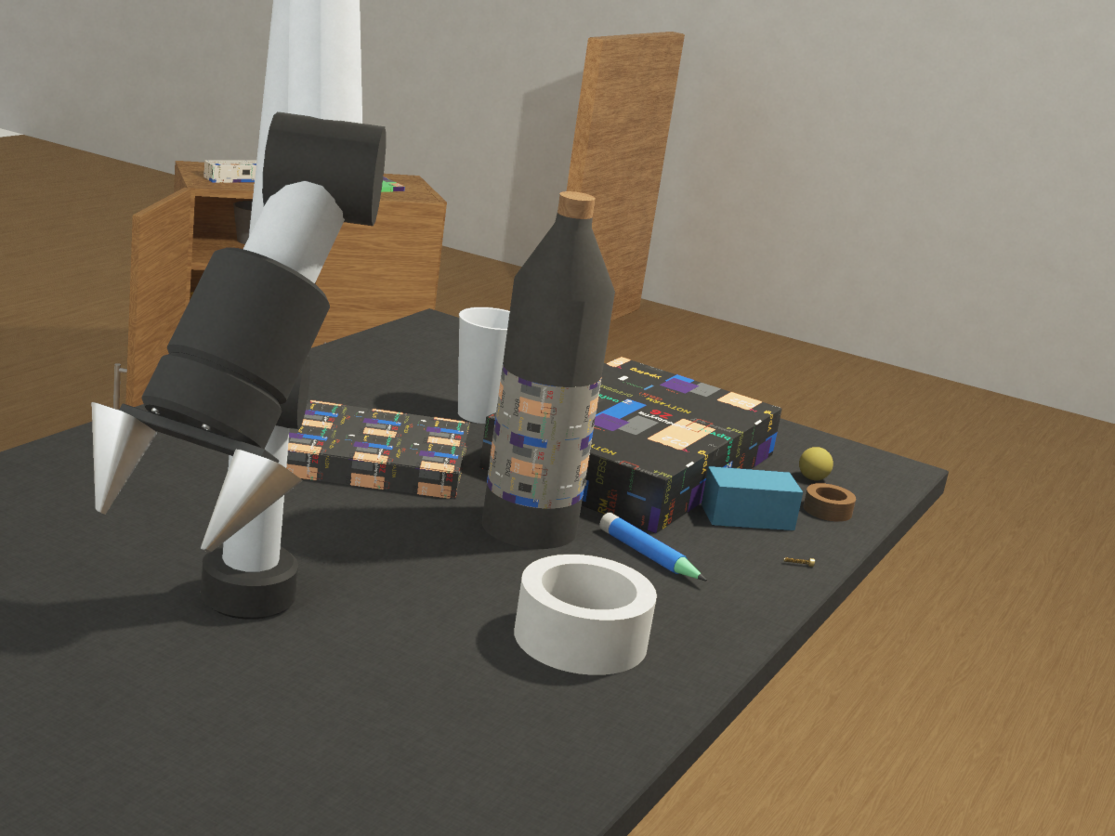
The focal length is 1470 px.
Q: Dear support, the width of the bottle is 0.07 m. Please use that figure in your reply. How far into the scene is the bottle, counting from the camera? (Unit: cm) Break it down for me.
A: Actual size ≈ 7.0 cm (your figure)
Opposite edges: (502, 362), (602, 377)
Size in the image = sqrt((602 - 502)^2 + (377 - 362)^2) = 101 px
Depth = focal length * actual size / size in the image = 1470 * 7.0 / 101 = 101.9 cm
